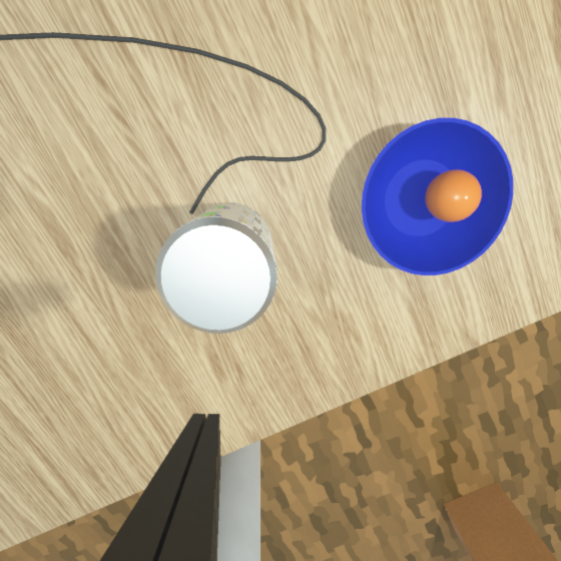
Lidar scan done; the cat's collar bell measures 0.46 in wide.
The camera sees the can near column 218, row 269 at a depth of 7.7 in.
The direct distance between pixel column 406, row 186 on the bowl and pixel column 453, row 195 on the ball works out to 1.8 in.
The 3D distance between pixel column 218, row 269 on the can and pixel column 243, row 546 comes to 18 in.
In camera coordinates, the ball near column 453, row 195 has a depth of 10.6 in.
